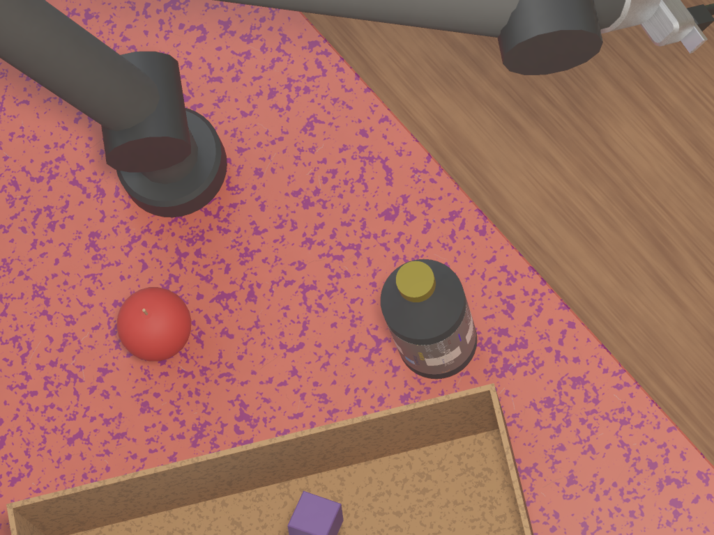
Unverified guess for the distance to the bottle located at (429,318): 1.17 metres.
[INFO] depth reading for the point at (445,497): 1.97 metres
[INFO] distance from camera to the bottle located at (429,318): 1.89 metres
